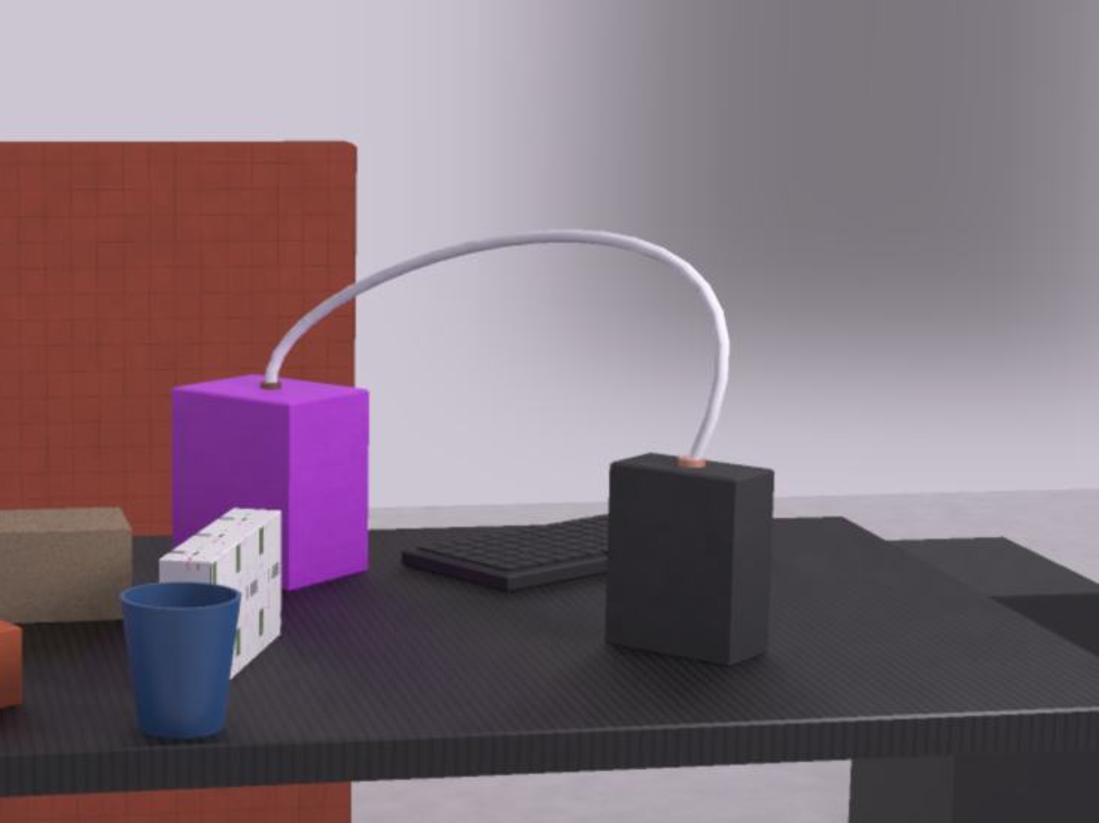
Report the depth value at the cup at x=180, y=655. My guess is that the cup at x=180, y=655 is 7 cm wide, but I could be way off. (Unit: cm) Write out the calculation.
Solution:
True size: about 6.6 cm
Opposite edges: (130, 660), (231, 660)
Size in pixels = 231 - 130 = 101 px
Focal length: about 2650 px
Depth = focal length * true size / size in pixels = 2650 * 6.6 / 101 = 173.2 cm
